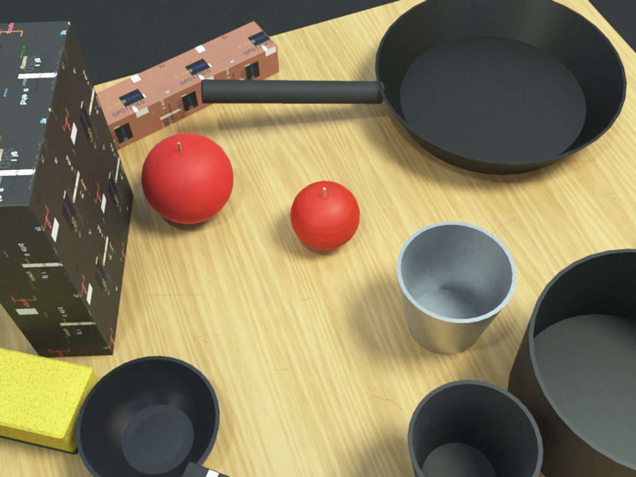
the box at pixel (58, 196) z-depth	51.3 centimeters
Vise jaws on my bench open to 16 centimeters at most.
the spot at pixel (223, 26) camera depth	175.7 centimeters
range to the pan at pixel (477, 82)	79.1 centimeters
